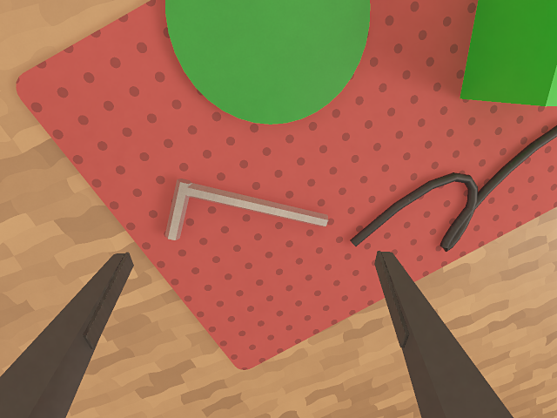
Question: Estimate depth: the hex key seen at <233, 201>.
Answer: Roughly 18 centimetres.

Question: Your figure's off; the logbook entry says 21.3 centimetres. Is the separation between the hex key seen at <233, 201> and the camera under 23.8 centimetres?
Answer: Yep.

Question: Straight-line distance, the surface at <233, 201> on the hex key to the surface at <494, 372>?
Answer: Roughly 31.4 centimetres.

